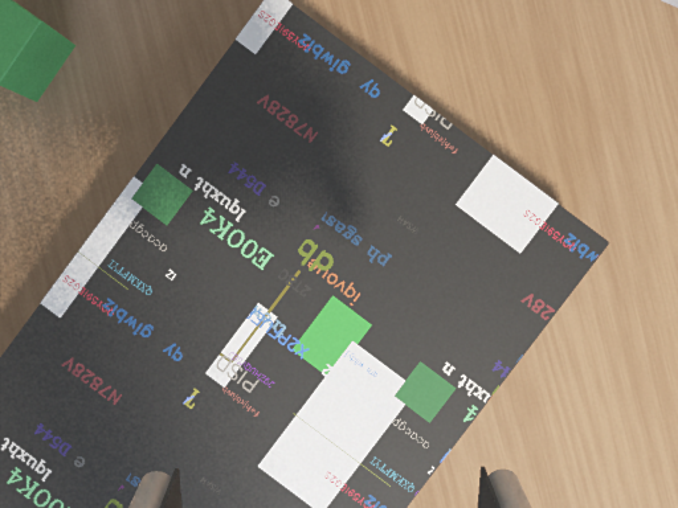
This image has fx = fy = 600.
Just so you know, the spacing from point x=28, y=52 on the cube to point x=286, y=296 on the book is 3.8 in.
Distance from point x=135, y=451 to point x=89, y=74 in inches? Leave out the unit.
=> 4.3
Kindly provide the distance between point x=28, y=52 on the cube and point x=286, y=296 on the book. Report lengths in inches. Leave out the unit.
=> 3.8
